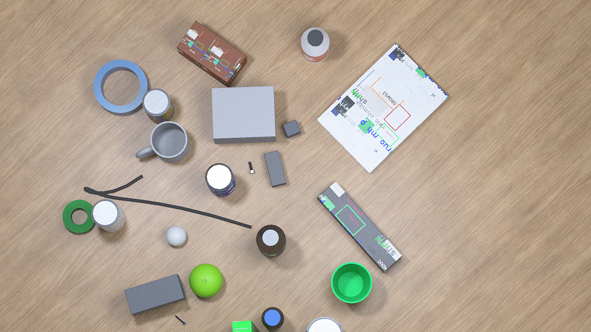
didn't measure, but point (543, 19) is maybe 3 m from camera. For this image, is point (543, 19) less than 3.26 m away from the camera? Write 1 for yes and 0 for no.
0
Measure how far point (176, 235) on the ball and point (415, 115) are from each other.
Just about 0.52 m.
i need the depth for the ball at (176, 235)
Roughly 3.76 m from the viewpoint.
